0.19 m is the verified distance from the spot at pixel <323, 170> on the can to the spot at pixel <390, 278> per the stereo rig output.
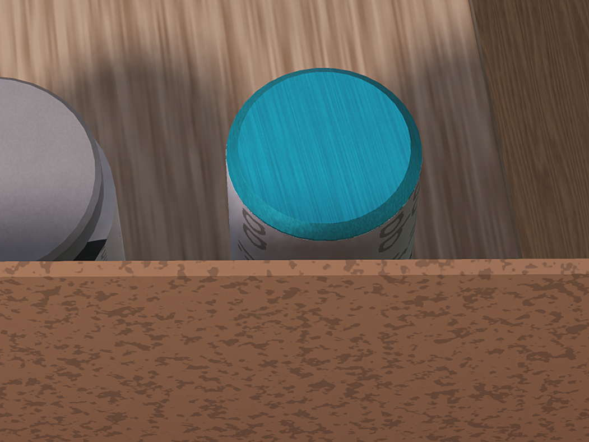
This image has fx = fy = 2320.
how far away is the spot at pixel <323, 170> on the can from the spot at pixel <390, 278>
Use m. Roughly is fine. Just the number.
0.19
